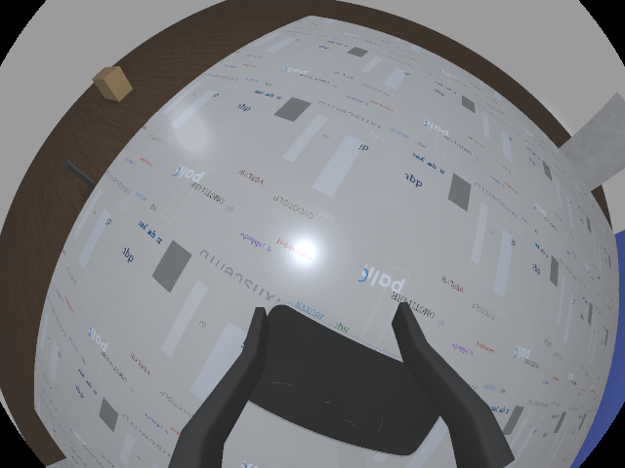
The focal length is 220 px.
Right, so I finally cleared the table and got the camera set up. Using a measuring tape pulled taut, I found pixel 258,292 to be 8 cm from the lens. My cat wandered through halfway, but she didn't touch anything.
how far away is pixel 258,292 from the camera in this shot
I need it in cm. You said it's 8 cm.
